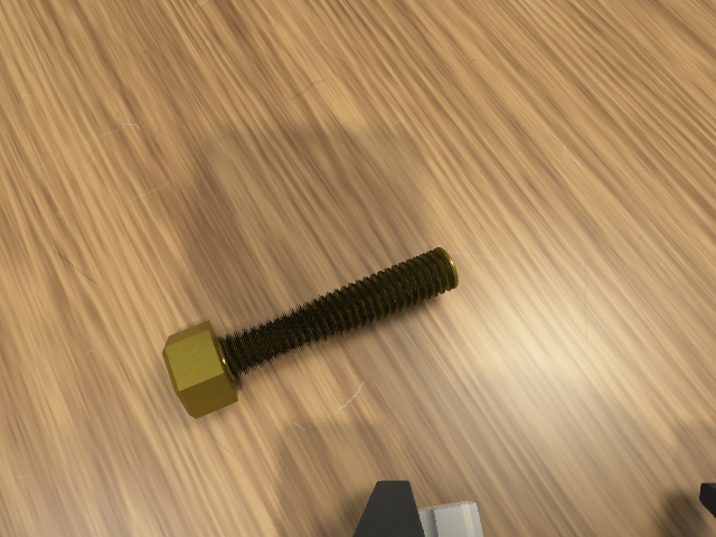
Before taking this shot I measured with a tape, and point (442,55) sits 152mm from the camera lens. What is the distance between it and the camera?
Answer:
152mm.
